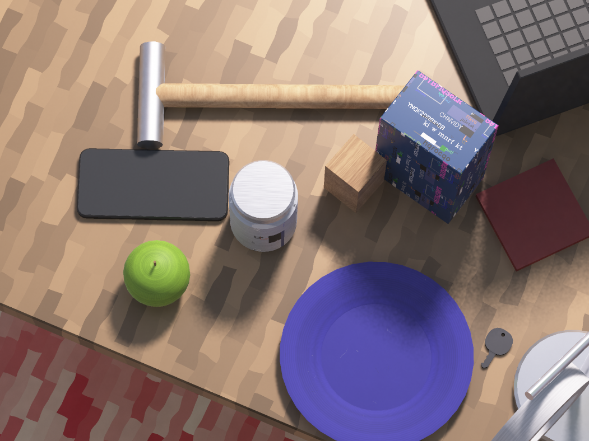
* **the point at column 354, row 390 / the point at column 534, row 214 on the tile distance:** 0.3 m.
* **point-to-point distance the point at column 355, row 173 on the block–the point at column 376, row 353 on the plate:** 0.2 m.
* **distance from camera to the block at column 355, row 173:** 2.2 m.
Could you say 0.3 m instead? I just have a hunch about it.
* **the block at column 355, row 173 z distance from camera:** 2.2 m.
